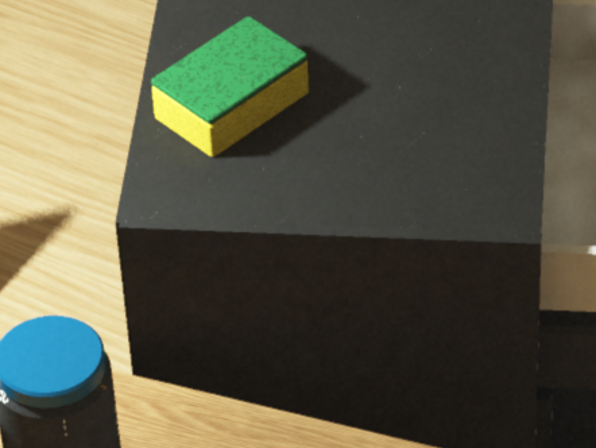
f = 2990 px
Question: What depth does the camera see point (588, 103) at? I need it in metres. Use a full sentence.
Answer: Point (588, 103) sits 2.32 meters from the camera.

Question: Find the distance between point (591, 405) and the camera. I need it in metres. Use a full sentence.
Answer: Measured from the camera, point (591, 405) is 2.44 meters away.

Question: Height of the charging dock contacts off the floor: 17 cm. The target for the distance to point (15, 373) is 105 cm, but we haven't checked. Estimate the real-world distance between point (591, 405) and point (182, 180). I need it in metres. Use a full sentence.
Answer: The Euclidean distance from point (591, 405) to point (182, 180) measures 0.46 meters.

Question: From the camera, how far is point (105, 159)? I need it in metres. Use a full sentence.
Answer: The depth of point (105, 159) is 2.81 meters.

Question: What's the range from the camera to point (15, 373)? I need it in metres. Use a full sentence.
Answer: Point (15, 373) sits 2.01 meters from the camera.

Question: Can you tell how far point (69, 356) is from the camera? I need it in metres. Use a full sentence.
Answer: The camera sees point (69, 356) at a depth of 2.02 meters.

